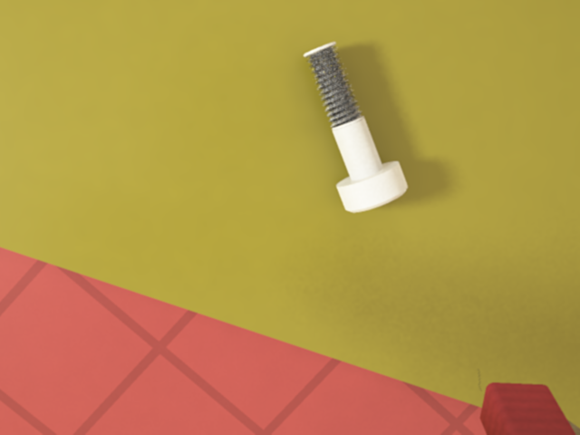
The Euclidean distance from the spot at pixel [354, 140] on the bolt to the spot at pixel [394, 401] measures 88 mm.
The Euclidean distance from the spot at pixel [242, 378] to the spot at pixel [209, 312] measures 24 mm.
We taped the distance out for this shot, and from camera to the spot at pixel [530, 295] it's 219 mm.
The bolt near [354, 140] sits 192 mm from the camera.
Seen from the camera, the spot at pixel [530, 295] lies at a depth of 219 mm.
